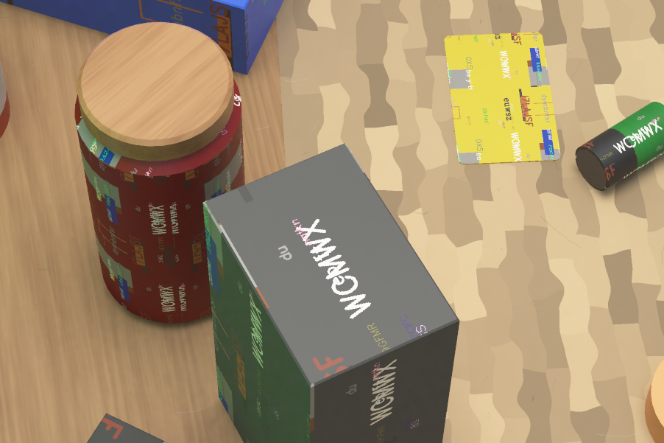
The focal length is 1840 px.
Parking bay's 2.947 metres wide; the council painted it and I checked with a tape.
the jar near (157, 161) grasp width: 0.072 metres
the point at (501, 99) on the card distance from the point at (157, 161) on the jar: 0.257 metres
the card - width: 0.054 metres
